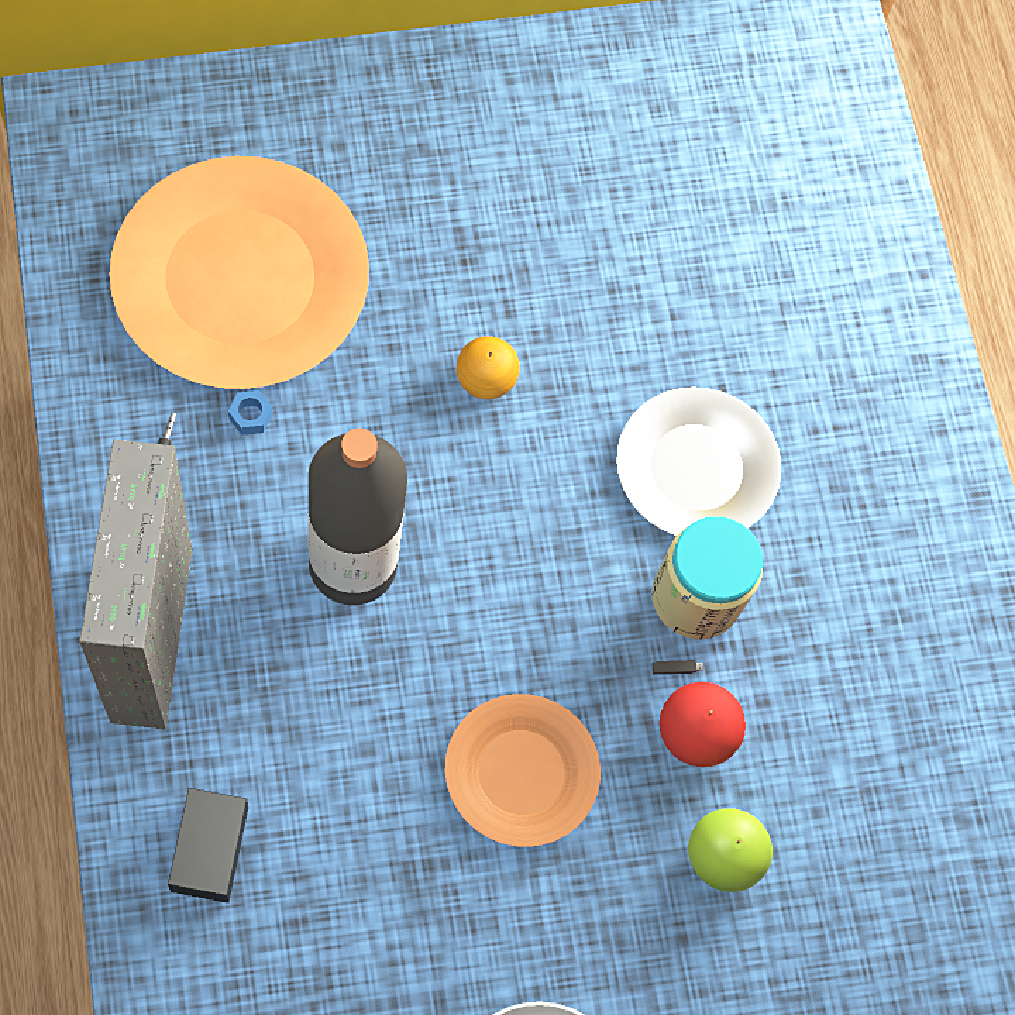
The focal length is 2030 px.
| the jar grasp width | 0.08 metres |
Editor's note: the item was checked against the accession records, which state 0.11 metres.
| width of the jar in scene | 0.11 metres |
